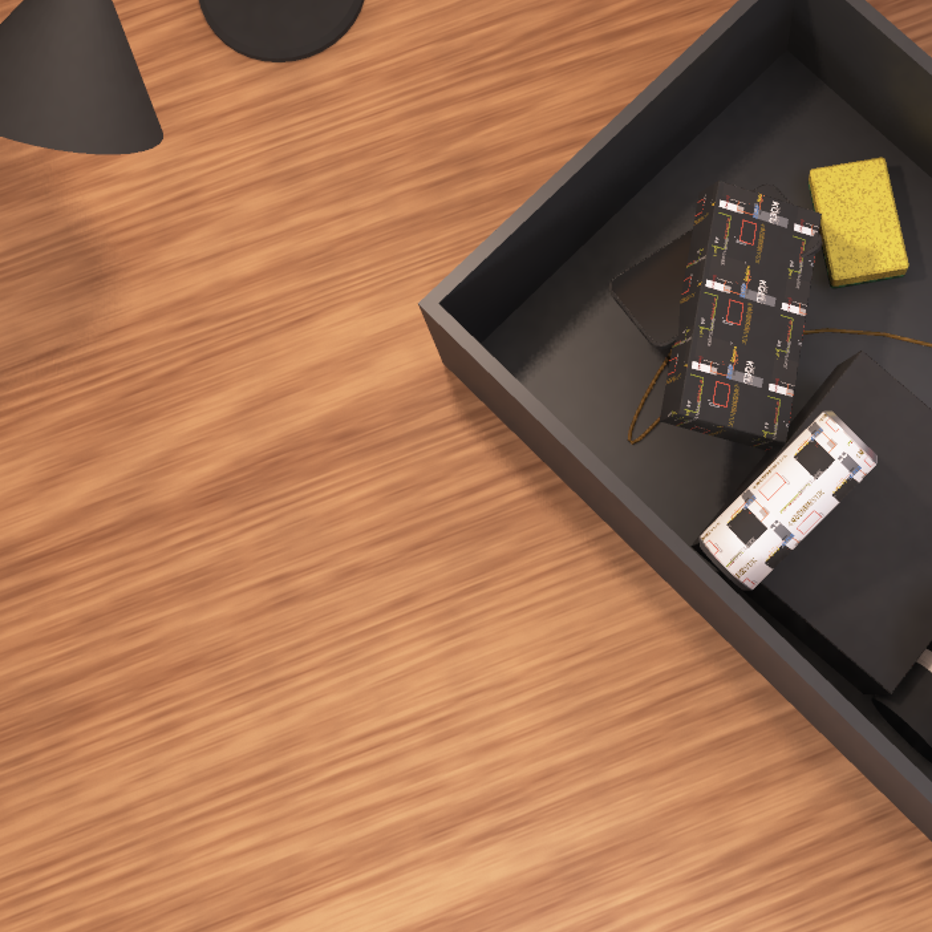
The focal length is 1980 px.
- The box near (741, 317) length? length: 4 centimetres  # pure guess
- About 19 centimetres.
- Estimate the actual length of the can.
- About 13 centimetres.
